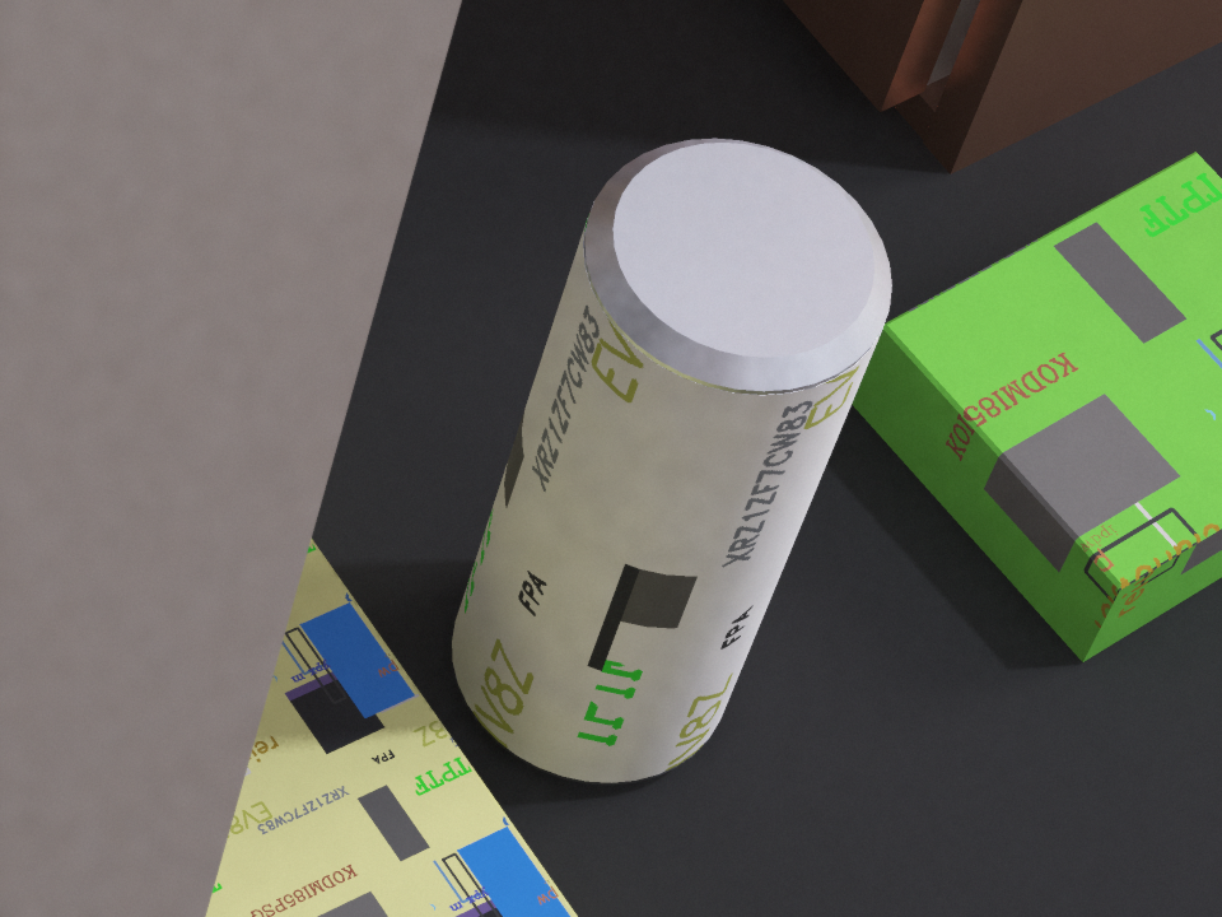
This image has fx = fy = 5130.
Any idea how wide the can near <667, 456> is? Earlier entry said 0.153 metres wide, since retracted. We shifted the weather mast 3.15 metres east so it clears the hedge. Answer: Close to 0.052 metres.
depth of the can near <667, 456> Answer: The can near <667, 456> sits about 0.864 metres away.
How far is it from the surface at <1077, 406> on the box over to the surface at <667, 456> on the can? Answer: Somewhere around 0.152 metres.
